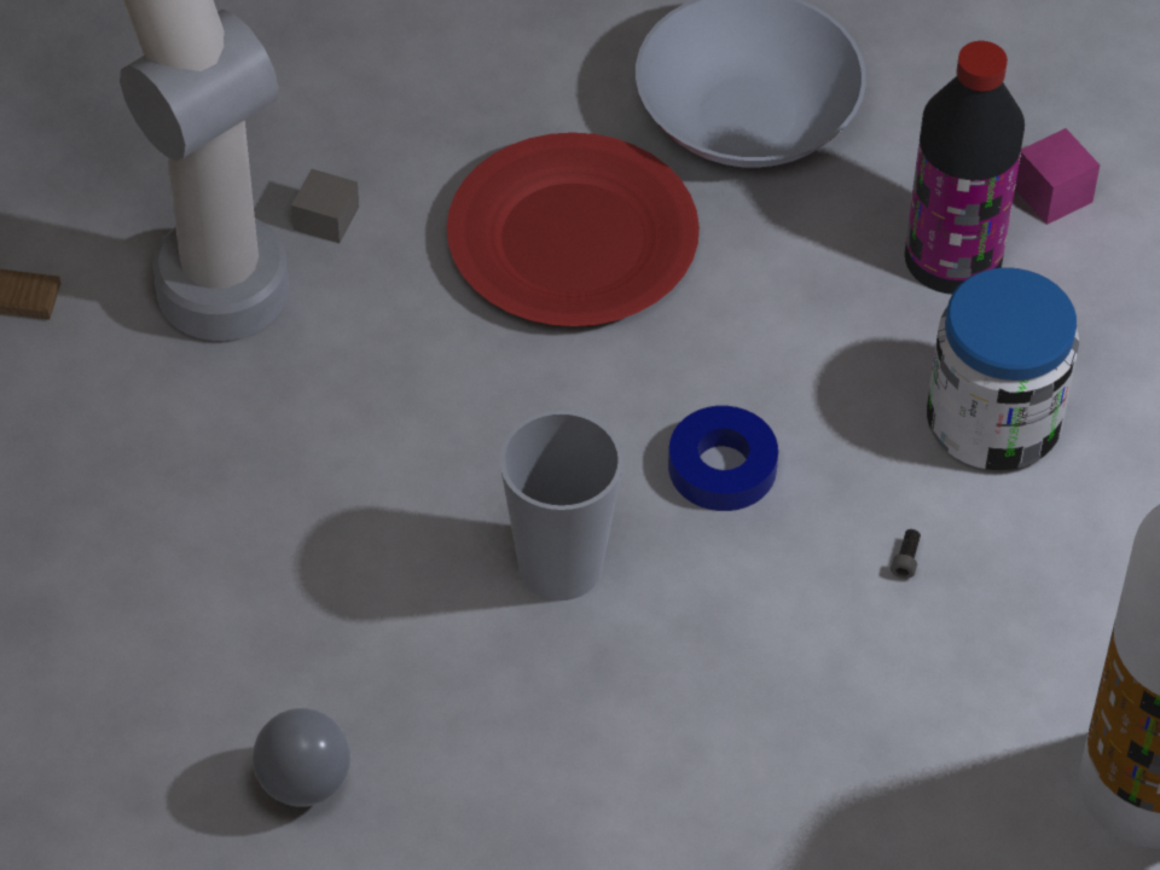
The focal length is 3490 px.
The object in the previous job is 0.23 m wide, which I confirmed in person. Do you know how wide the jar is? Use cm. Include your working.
Distance from the camera ≈ 212.7 cm
Edge pixels: (934, 355), (1071, 382)
Size in the image = √((1071 − 934)² + (382 − 355)²) = 140 px
Physical size = distance from the camera × size in the image / focal length = 212.7 × 140 / 3490 = 8.5 cm
